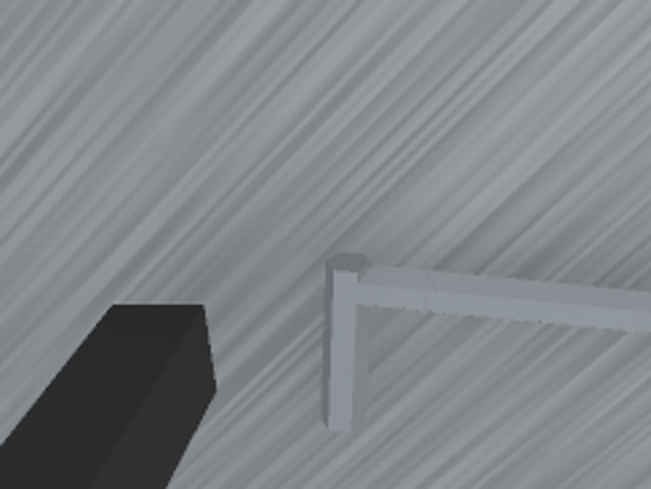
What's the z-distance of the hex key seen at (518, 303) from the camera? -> About 12.4 centimetres.
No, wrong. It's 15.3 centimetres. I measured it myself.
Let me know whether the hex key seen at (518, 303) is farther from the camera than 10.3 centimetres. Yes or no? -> Yes.
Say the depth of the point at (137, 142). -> About 16 centimetres.
